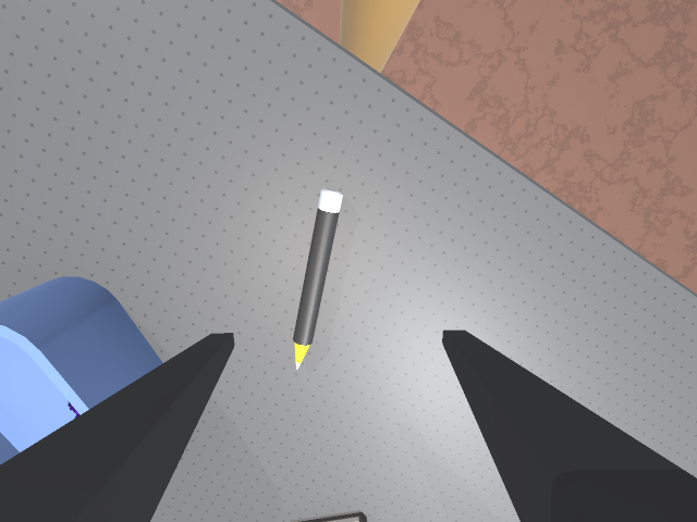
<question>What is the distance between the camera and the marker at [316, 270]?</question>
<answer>188 mm.</answer>
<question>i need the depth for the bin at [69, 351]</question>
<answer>159 mm.</answer>
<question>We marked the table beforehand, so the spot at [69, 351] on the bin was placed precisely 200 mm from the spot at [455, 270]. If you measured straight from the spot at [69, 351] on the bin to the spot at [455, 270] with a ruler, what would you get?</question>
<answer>200 mm.</answer>
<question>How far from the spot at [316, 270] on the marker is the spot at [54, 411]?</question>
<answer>190 mm.</answer>
